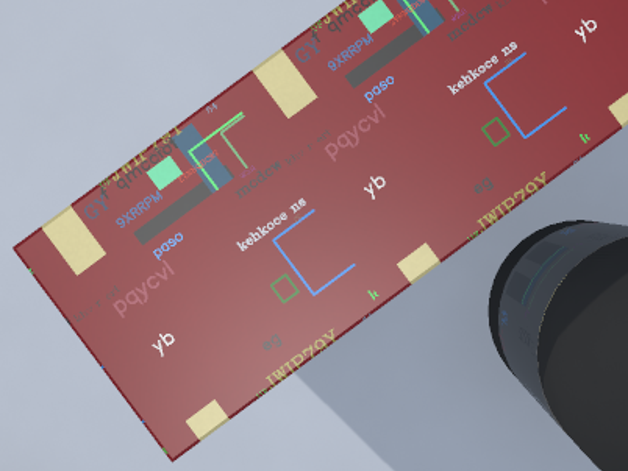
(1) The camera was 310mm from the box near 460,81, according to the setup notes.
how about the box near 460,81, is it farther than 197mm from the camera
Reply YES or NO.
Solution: YES
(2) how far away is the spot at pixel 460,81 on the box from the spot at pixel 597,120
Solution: 31mm
